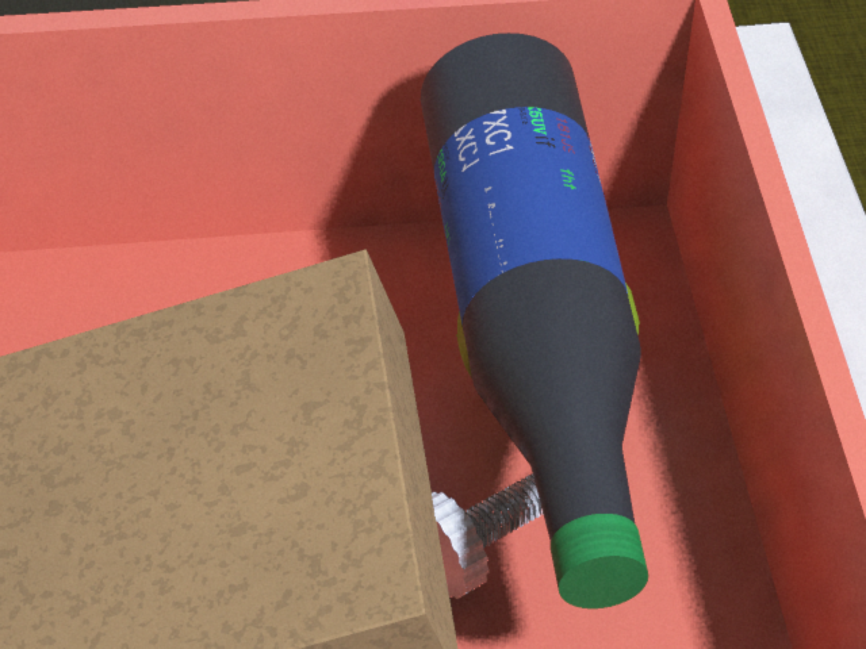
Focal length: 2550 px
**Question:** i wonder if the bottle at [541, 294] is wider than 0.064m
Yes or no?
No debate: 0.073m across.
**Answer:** yes

